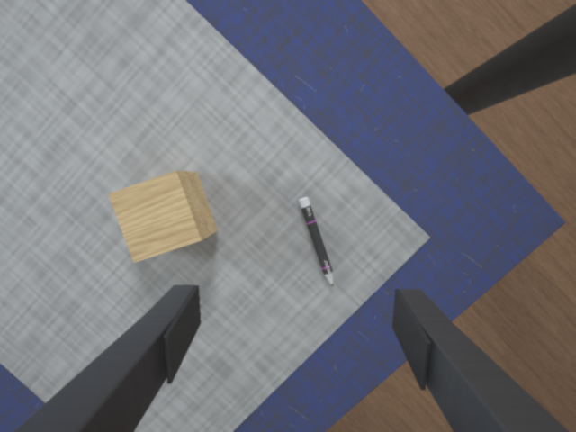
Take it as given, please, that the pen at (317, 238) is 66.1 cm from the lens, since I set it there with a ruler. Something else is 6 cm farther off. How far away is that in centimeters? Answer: 72.1 cm.
